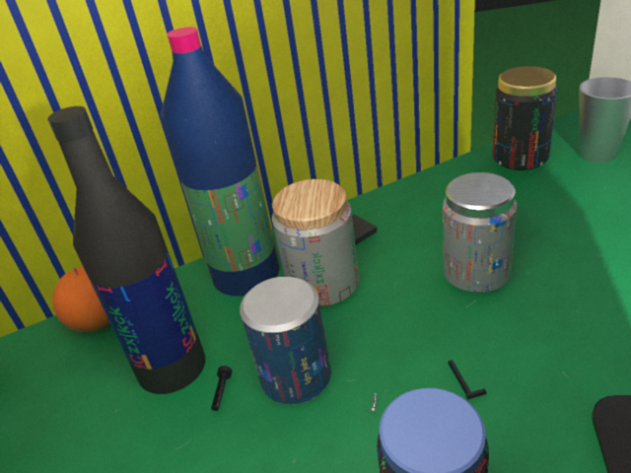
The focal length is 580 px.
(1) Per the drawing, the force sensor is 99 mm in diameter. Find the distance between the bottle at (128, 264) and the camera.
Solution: 511 mm
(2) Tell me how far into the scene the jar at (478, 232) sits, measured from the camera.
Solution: 612 mm
